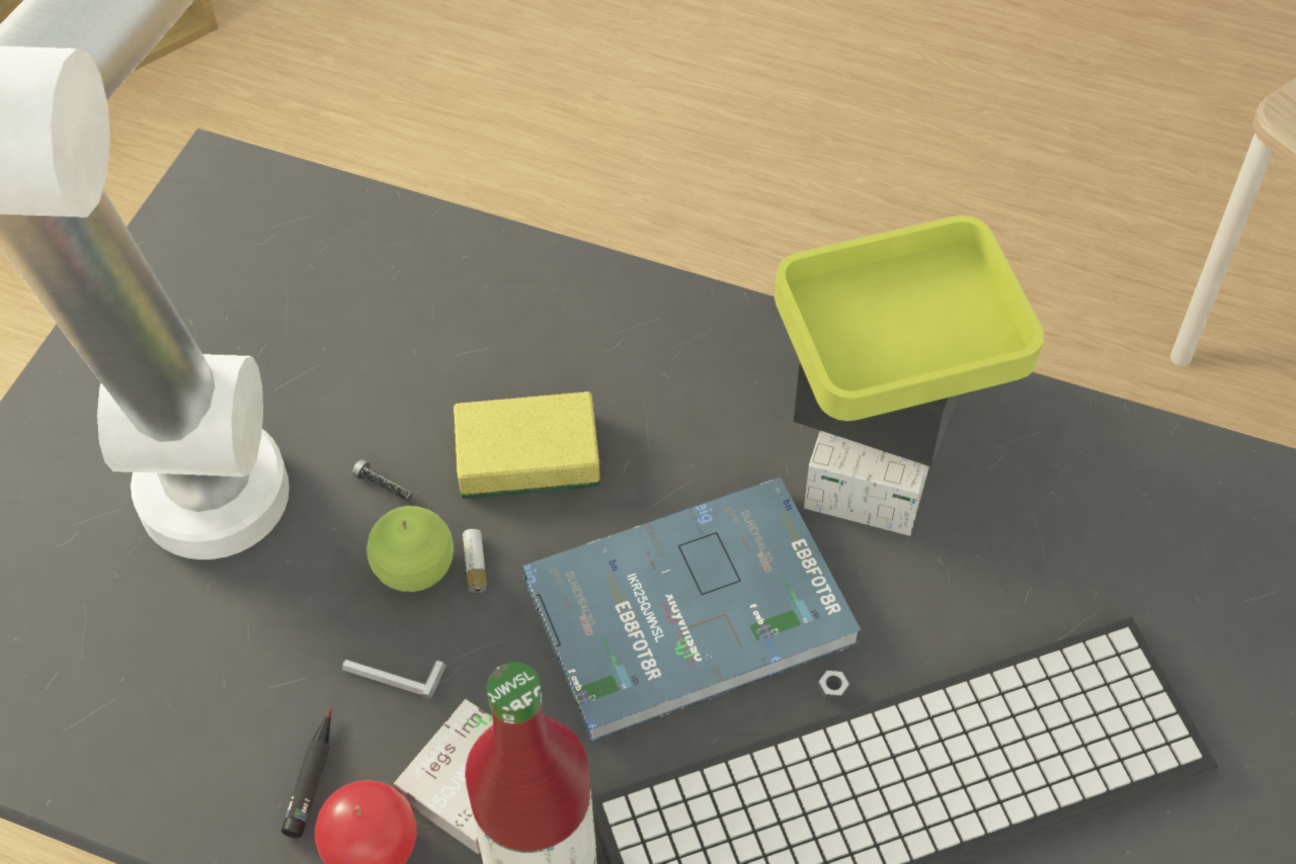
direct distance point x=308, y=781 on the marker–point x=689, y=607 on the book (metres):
0.31
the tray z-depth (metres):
1.36
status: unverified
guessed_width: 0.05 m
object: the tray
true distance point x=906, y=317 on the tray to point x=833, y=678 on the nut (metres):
0.28
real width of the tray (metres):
0.18
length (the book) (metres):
0.22
